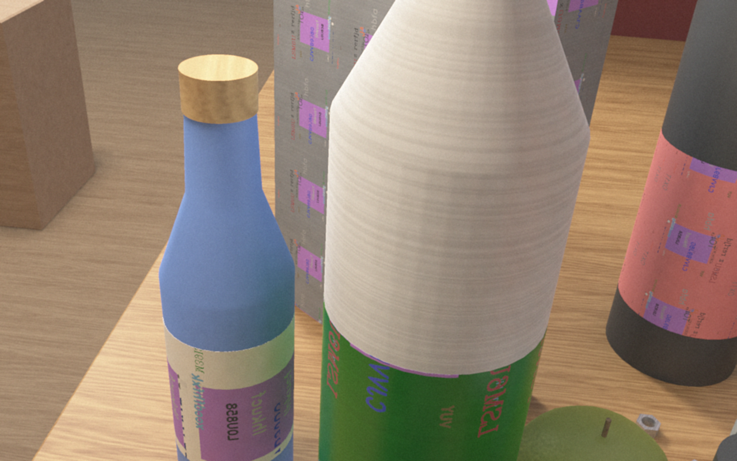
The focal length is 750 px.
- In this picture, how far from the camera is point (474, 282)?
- About 23.8 cm from the camera.
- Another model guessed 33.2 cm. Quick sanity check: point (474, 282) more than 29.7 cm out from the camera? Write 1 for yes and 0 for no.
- 0
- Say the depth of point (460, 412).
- About 26.7 cm.
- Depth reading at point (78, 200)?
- It's 215.7 cm away.
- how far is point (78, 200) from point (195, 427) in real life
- I get 196.9 cm.
